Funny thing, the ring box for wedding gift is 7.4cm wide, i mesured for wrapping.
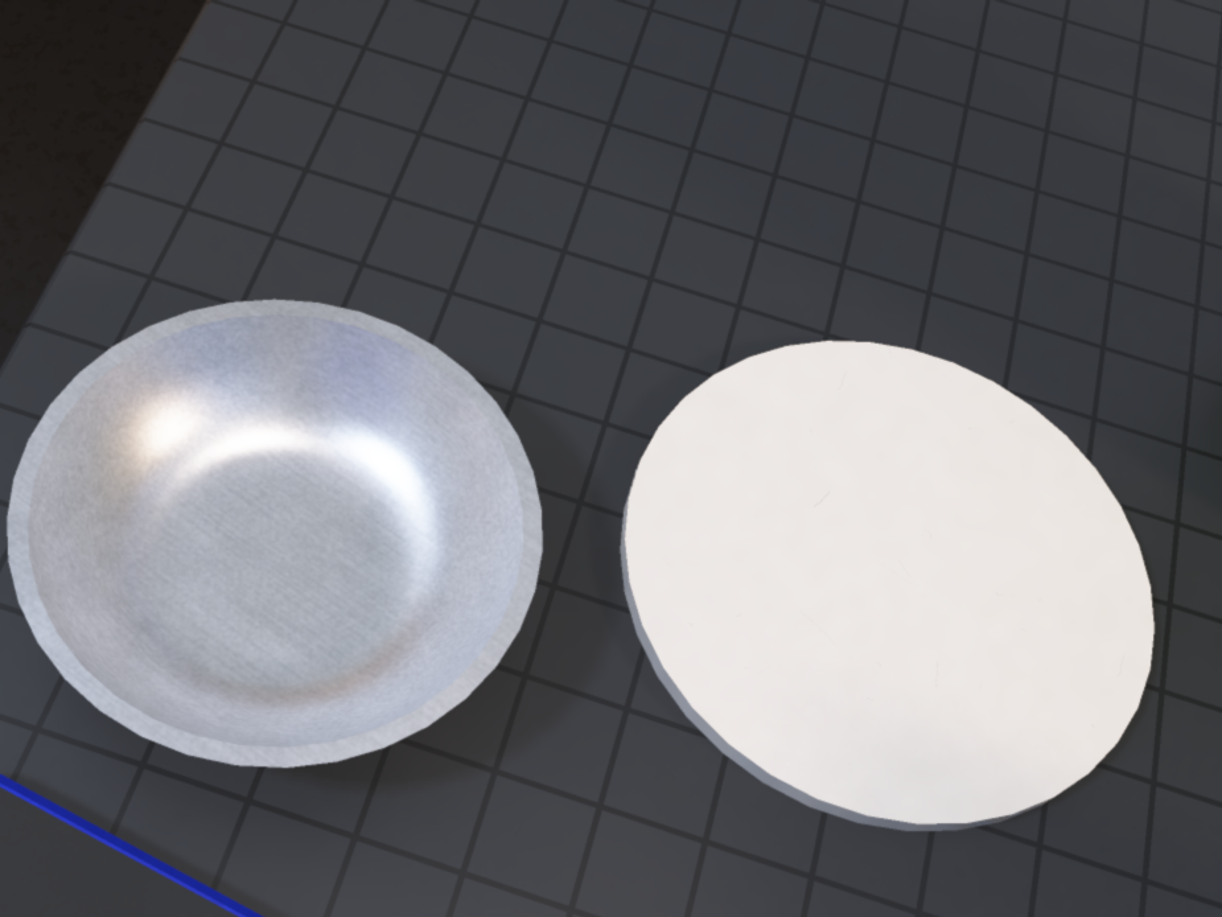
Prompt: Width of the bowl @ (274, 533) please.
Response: Roughly 8cm.

